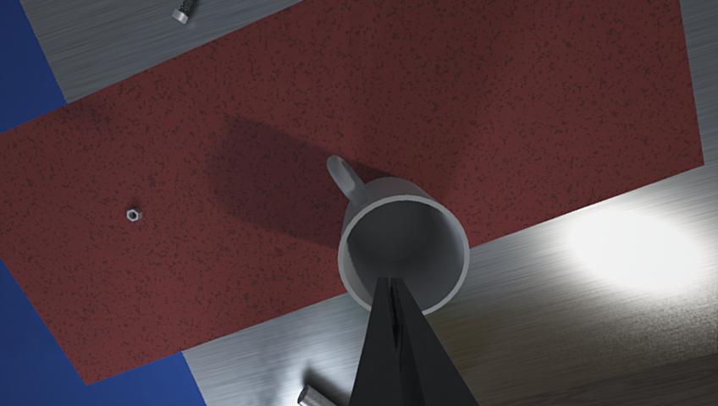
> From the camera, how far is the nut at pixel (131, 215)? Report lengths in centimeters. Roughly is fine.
27 centimetres.
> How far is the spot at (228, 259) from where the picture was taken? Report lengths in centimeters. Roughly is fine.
28 centimetres.
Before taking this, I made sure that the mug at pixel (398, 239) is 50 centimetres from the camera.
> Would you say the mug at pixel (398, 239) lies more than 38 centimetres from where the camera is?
Yes.
